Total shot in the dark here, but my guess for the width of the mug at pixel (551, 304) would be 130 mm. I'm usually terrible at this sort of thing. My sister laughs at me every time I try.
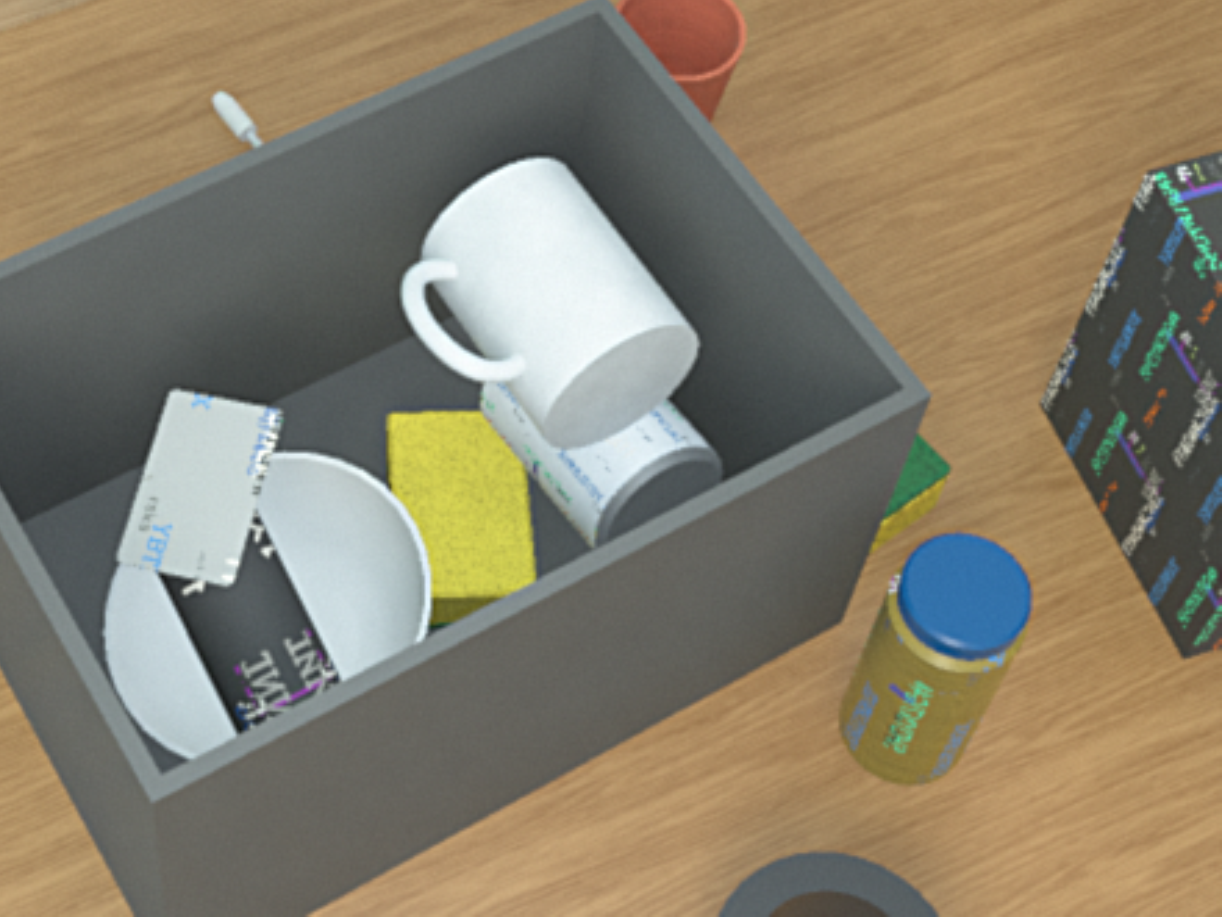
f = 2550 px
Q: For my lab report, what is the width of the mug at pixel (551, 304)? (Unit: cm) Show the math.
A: Distance from the camera ≈ 119.0 cm
Edges: (455, 203), (630, 426)
Apparent size = √((630 − 455)² + (426 − 203)²) = 283 px
Physical size = distance from the camera × apparent size / focal length = 119.0 × 283 / 2550 = 13.2 cm
